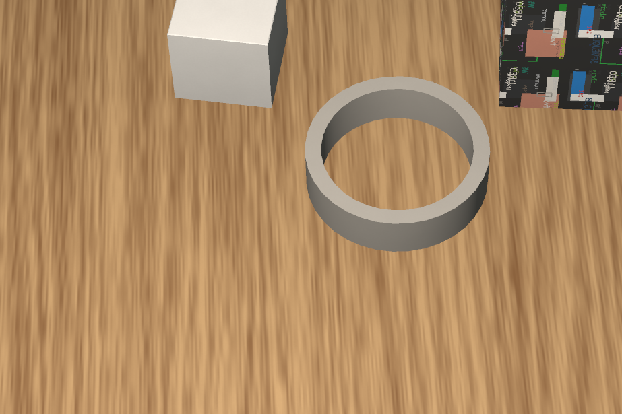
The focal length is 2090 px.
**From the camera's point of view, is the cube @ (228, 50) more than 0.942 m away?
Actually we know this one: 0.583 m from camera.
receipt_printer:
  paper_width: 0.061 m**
Nope.

